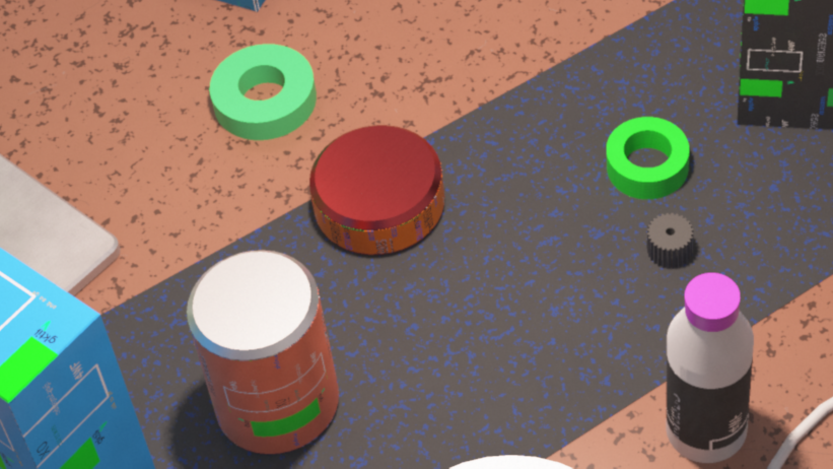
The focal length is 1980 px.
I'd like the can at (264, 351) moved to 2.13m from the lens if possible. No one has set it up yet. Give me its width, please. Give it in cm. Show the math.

Depth ≈ 112.1 cm
Edges: (203, 370), (325, 334)
Apparent size = √((325 - 203)² + (370 - 334)²) = 127 px
Real size = depth × apparent size / focal length = 112.1 × 127 / 1980 = 7.2 cm
